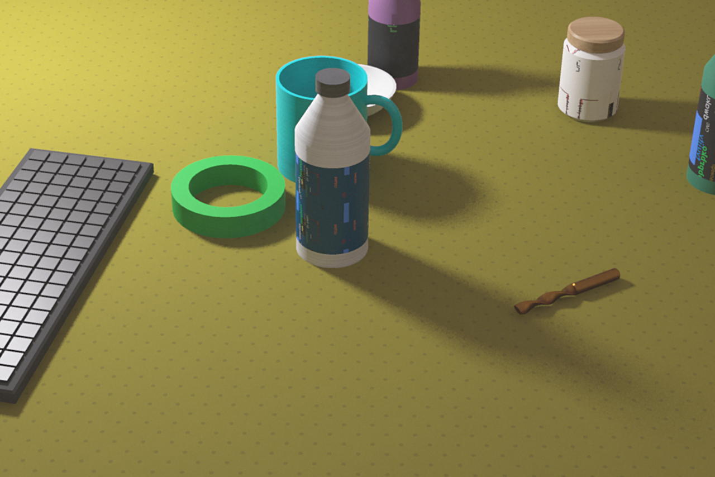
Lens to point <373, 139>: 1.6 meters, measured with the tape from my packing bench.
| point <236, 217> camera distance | 1.43 meters |
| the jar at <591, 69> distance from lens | 1.59 meters |
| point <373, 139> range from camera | 1.6 meters |
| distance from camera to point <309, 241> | 1.4 meters |
